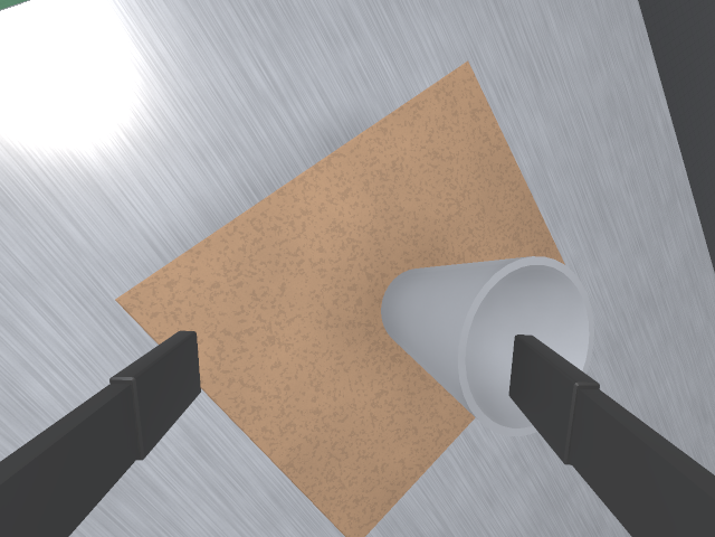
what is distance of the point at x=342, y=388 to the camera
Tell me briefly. About 18.2 cm from the camera.
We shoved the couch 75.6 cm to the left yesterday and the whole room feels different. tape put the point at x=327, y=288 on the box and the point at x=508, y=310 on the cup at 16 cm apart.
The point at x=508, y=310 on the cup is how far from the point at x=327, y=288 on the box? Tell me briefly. 16 cm
